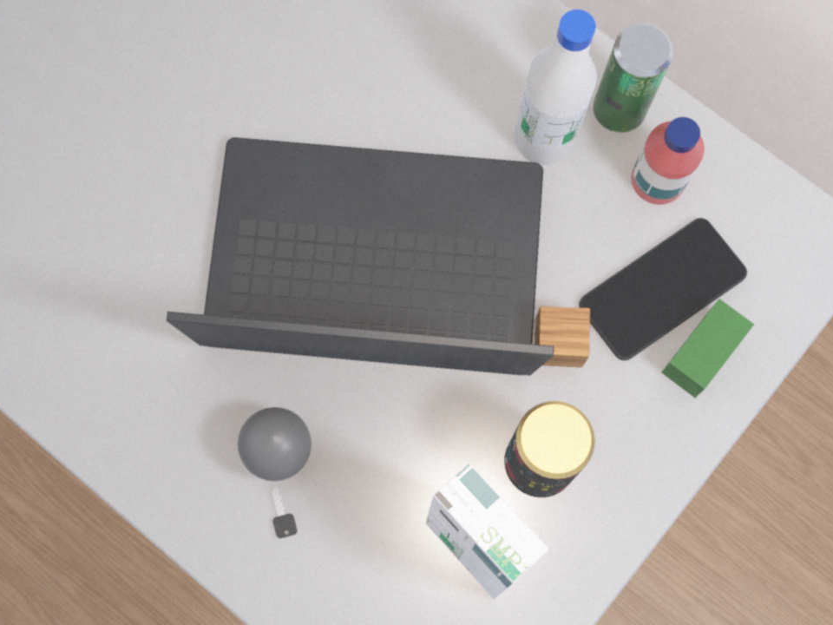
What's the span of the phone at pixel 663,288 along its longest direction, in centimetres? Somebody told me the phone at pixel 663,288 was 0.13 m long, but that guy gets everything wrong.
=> 15.4 cm
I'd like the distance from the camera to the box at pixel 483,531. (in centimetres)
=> 106.7 cm
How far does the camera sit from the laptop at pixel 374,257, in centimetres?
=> 130.8 cm
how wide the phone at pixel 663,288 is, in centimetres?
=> 7.3 cm
